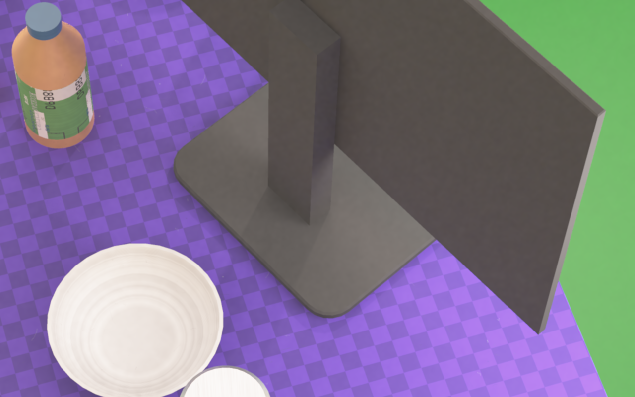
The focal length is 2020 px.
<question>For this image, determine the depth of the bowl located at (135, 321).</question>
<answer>That's 1.74 m.</answer>
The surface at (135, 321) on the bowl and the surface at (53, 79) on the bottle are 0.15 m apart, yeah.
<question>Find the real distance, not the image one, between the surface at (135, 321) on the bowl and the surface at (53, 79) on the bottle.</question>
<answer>I get 0.15 m.</answer>
